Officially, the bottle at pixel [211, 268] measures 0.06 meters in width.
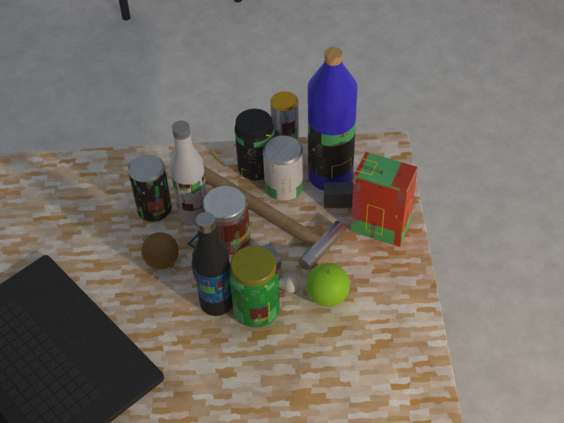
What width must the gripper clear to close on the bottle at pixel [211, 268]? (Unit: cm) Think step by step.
Physical size: about 6.0 cm, as given
No estimate is needed, so the answer is 6.0 cm.
